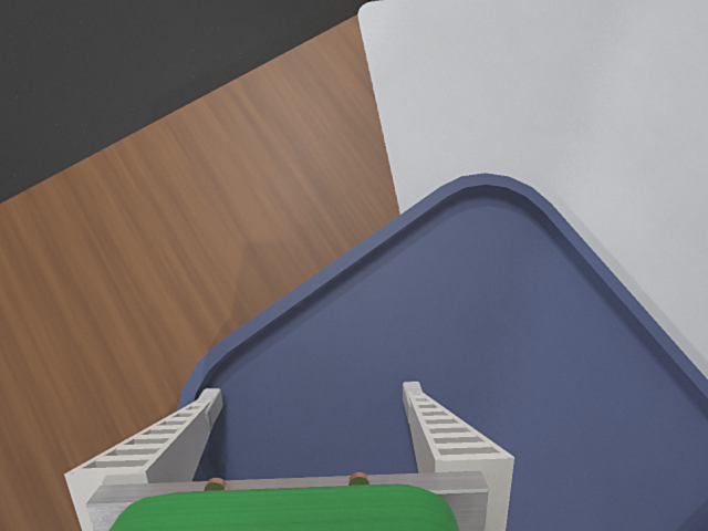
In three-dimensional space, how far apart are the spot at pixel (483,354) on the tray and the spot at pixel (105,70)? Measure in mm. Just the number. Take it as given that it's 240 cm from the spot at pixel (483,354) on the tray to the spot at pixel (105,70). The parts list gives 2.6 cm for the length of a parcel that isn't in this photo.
2400
